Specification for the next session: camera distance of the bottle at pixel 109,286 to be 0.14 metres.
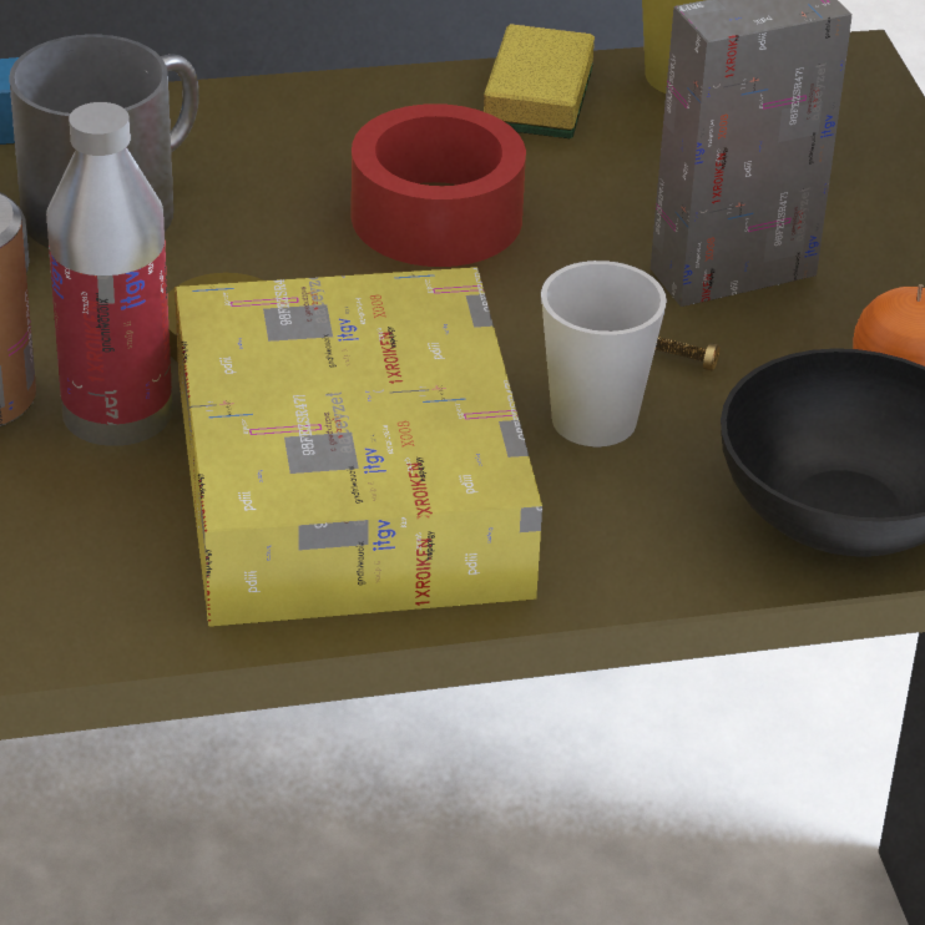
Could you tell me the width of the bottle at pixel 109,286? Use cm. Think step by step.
Distance ≈ 141.4 cm
Opposite edges: (51, 278), (165, 269)
Apparent size = √((165 − 51)² + (278 − 269)²) = 114 px
Focal length ≈ 2720 px
Physical size = distance × apparent size / focal length = 141.4 × 114 / 2720 = 5.9 cm
